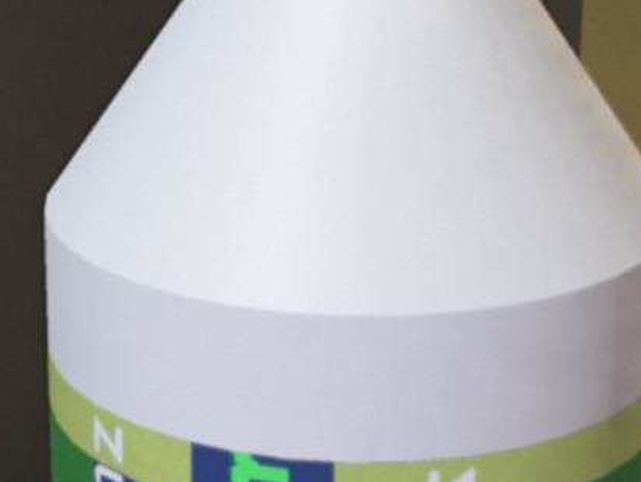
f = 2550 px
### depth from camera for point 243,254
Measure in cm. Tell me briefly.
That's 25.6 cm.

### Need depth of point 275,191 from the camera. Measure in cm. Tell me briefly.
The depth is 25.7 cm.

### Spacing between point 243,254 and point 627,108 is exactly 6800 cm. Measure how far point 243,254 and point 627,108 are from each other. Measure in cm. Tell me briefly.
About 283.3 cm, going by the photo. Is 6800 cm a typo?

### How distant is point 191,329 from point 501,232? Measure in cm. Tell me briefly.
I'd say 3.3 cm.

